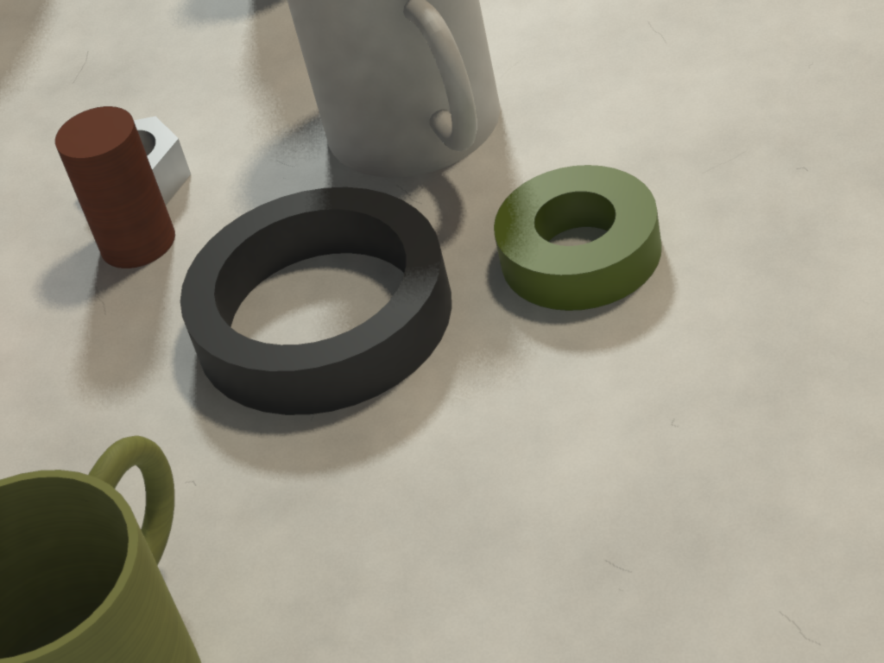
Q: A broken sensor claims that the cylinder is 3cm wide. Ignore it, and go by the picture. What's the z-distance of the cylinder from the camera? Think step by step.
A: Physical span ≈ 3.2 cm
Endpoints: (79, 201), (152, 173)
Span in pixels = √((152 - 79)² + (201 - 173)²) = 78 px
Focal length ≈ 1830 px
Depth = focal length · physical span / span in pixels = 1830 · 3.2 / 78 = 75.1 cm
